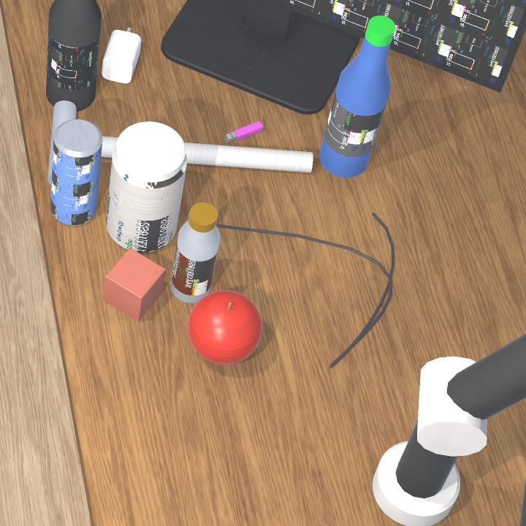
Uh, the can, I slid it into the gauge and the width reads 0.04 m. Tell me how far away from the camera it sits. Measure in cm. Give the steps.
Physical span ≈ 4.0 cm (from the question)
Edge pixels: (52, 170), (98, 174)
Apparent span = √((98 - 52)² + (174 - 170)²) = 46 px
Focal length ≈ 1590 px
Distance from the camera = focal length · physical span / apparent span = 1590 · 4.0 / 46 = 138.3 cm
